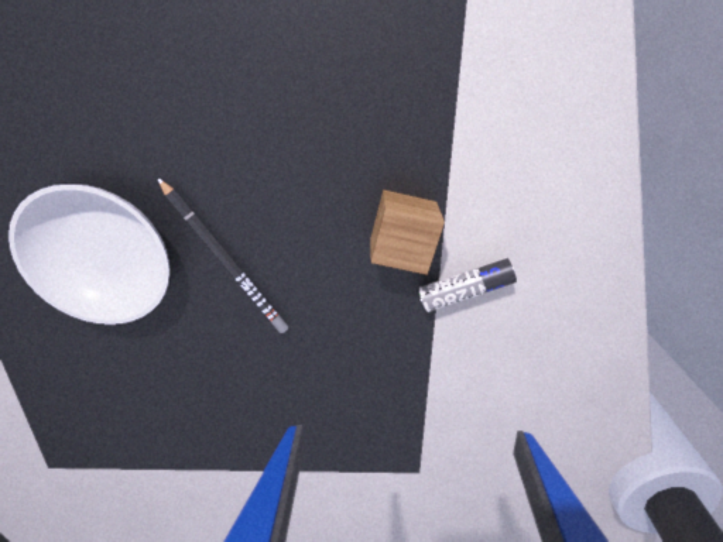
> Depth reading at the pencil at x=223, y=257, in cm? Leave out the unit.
31.8
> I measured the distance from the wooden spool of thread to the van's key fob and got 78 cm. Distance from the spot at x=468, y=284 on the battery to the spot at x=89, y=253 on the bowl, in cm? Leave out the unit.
26.2
